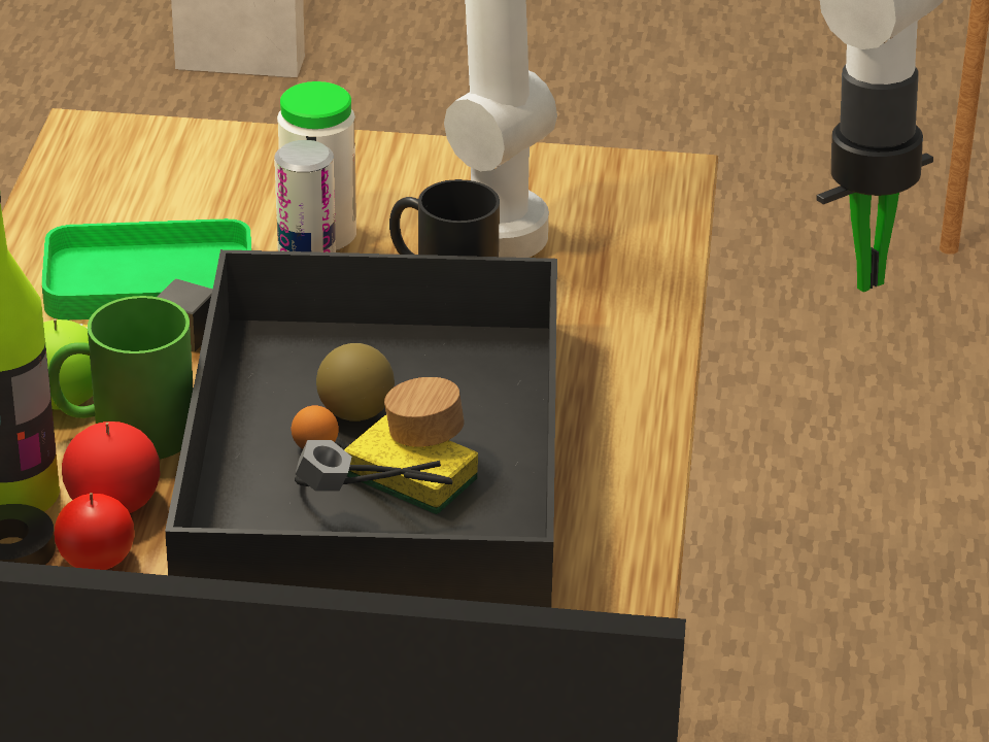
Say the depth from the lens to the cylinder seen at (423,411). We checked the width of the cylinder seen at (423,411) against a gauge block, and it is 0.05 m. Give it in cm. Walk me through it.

Physical span: about 5.0 cm (as stated)
Edges: (388, 417), (461, 405)
Span in pixels = sqrt((461 - 388)^2 + (417 - 405)^2) = 74 px
Focal length: about 2750 px
Depth = focal length * physical span / span in pixels = 2750 * 5.0 / 74 = 185.8 cm
